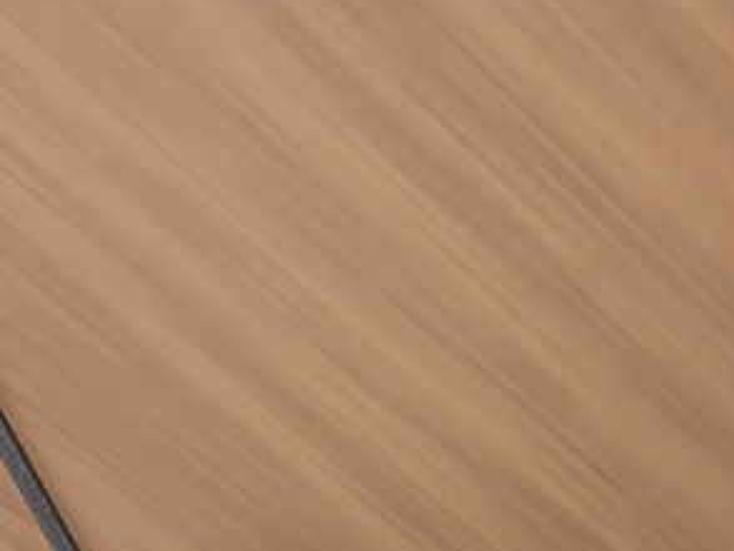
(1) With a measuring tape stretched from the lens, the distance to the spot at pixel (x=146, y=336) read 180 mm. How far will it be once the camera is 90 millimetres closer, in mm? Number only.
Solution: 90
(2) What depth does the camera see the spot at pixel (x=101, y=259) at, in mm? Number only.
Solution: 174
